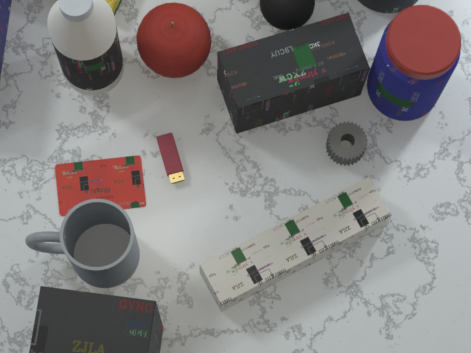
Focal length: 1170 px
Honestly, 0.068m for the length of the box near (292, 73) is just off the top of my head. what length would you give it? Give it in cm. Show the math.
Depth ~ 113.9 cm
Edge pixels: (222, 94), (362, 50)
Apparent span = sqrt((362 - 222)**2 + (94 - 50)**2) = 147 px
Actual span = depth * apparent span / focal length = 113.9 * 147 / 1170 = 14.3 cm
